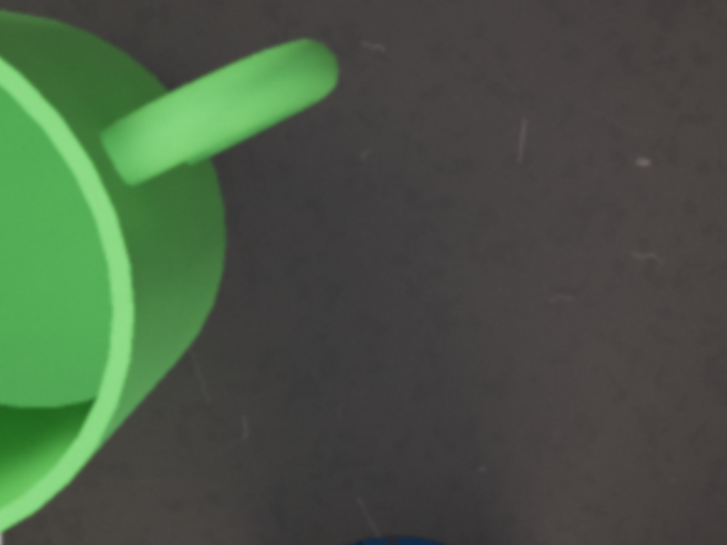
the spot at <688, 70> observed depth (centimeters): 23.6
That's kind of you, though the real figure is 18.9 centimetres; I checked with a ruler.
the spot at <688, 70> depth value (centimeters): 18.9
